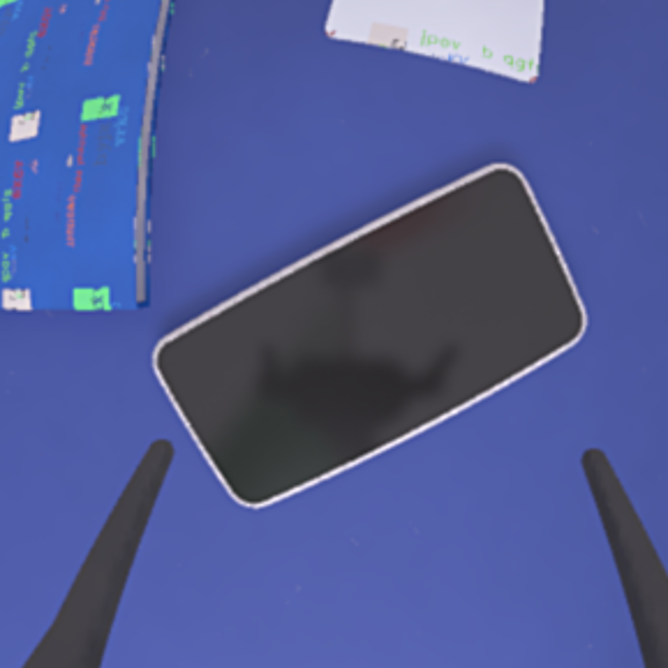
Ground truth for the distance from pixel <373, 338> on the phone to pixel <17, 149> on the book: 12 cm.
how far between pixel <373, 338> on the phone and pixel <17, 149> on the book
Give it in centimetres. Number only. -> 12
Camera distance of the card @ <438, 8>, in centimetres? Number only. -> 10.3
